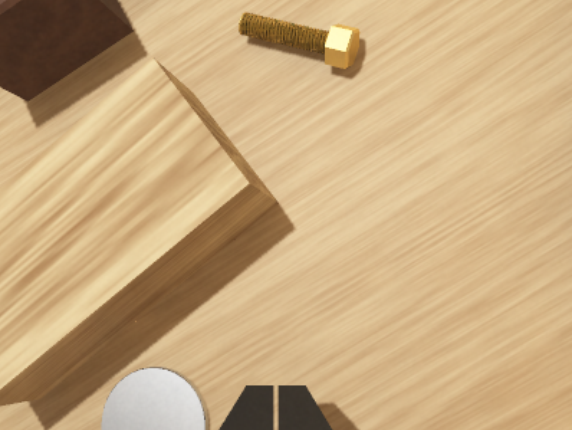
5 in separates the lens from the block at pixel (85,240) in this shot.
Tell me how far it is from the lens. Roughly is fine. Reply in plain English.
The depth is 5 in.
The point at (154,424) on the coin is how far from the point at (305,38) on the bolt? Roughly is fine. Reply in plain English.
3 in
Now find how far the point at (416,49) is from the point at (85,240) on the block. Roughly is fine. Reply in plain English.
I get 3 in.
